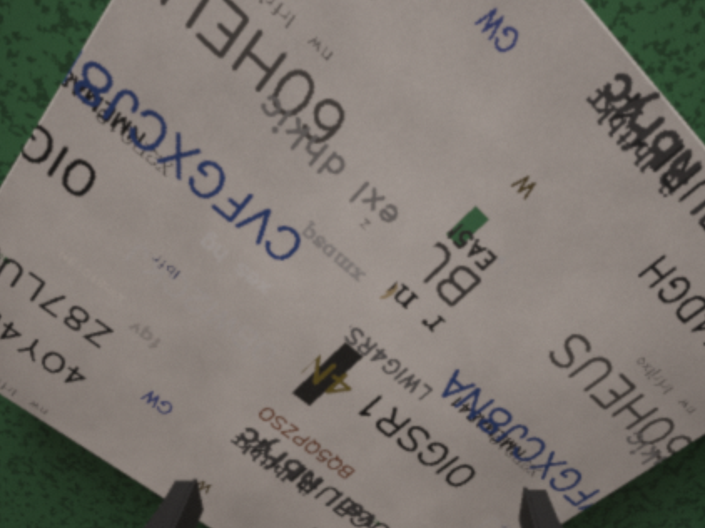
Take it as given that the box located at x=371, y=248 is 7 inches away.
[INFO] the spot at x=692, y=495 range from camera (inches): 10
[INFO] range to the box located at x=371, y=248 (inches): 7
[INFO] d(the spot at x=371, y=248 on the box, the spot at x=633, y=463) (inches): 5
